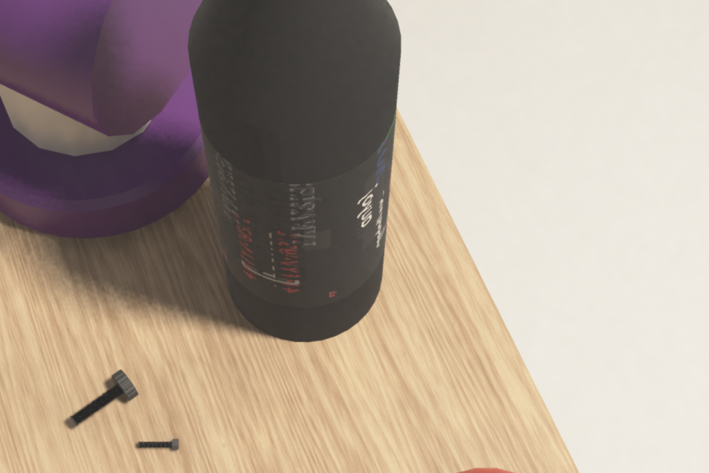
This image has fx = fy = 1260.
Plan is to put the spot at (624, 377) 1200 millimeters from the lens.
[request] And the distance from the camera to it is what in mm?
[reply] 1503 millimeters
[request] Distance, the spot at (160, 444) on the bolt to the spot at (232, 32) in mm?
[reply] 227 millimeters
